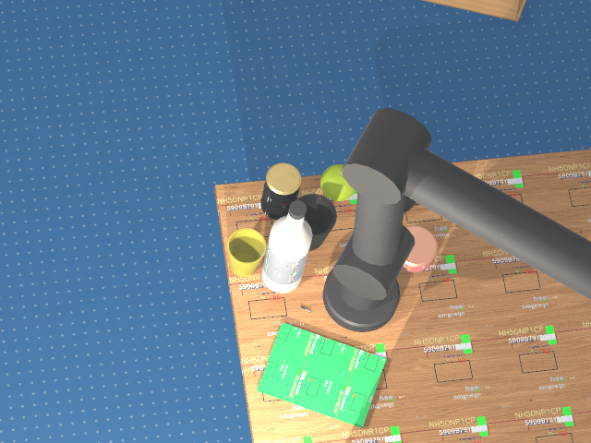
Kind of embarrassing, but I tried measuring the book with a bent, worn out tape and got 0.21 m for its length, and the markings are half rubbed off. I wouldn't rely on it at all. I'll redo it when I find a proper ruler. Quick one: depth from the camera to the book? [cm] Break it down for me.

Actual size ≈ 20.4 cm
Edge pixels: (268, 356), (373, 393)
Size in the image = √((373 − 268)² + (393 − 356)²) = 111 px
Focal length ≈ 2210 px
Distance = focal length × actual size ÷ size in the image = 2210 × 20.4 ÷ 111 = 406.2 cm
